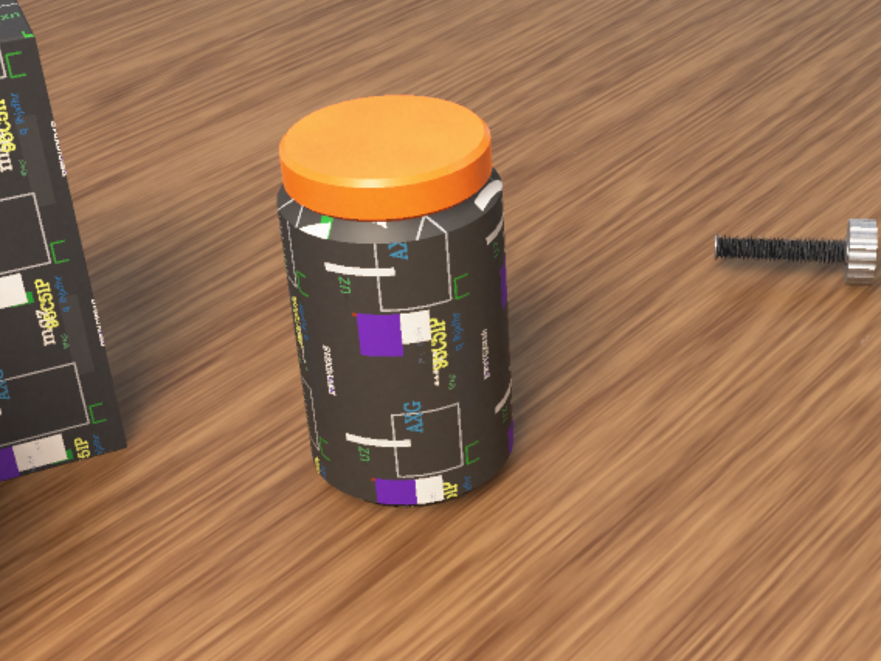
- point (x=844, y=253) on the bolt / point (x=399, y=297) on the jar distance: 248mm
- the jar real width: 72mm
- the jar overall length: 142mm
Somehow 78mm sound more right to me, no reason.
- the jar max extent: 142mm
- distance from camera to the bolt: 655mm
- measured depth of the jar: 487mm
